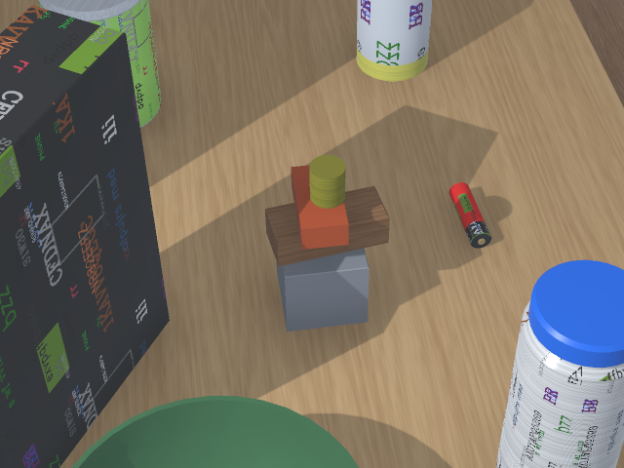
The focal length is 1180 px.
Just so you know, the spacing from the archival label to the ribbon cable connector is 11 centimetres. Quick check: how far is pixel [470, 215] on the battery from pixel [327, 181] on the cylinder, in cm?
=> 15.3 centimetres.
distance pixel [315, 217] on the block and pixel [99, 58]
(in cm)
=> 16.7 centimetres.
